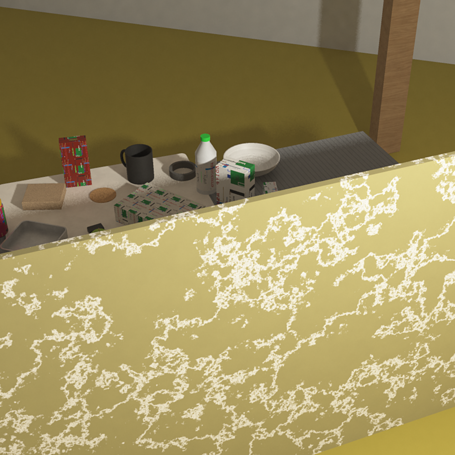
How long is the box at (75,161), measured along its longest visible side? 17 cm end to end.
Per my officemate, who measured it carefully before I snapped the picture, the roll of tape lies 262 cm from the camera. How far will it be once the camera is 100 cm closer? It works out to 162 cm.
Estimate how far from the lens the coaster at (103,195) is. The depth is 249 cm.
